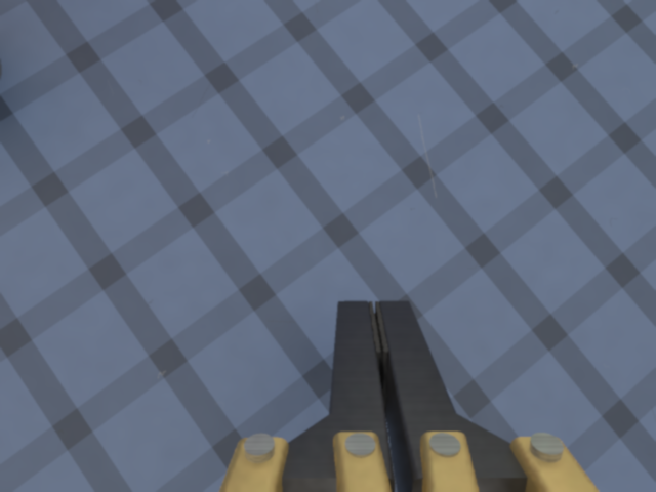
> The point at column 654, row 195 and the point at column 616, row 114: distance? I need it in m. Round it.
I get 0.03 m.
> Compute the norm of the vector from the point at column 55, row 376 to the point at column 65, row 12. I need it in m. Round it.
roughly 0.13 m
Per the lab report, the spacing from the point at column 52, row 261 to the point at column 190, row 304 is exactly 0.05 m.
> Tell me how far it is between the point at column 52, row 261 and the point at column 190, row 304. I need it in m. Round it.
That's given as 0.05 m.
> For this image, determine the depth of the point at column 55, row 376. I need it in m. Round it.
The camera is 0.16 m from the point at column 55, row 376.
